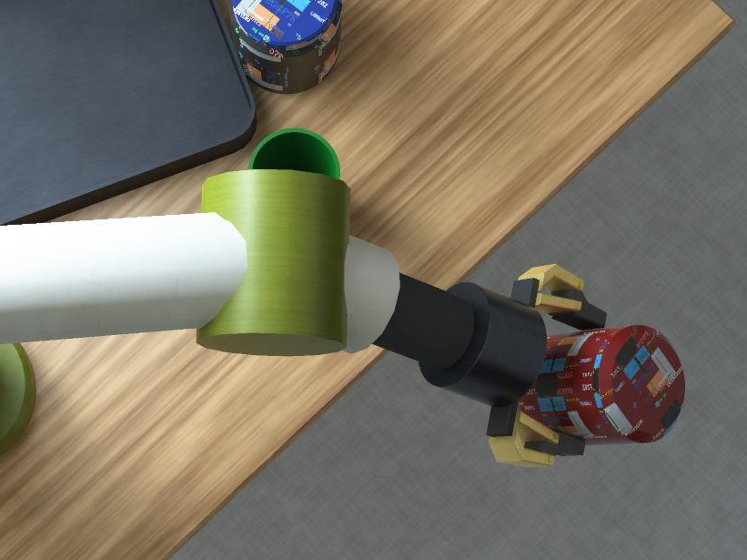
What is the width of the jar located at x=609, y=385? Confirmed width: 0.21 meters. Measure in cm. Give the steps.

True size ≈ 21.0 cm (as stated)
There's nothing to calculate: the width is 21.0 cm.
